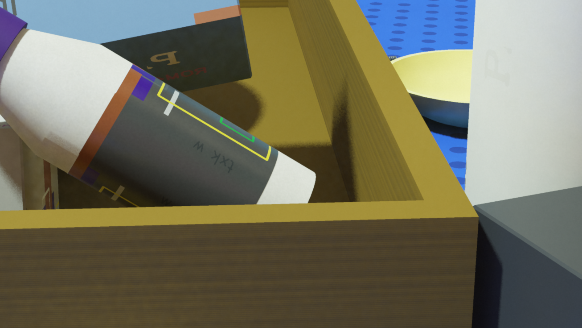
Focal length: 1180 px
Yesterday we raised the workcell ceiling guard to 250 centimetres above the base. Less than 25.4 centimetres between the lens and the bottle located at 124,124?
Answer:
no
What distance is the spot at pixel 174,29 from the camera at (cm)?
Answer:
44.9 centimetres
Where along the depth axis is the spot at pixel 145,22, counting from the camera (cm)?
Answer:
44.9 centimetres
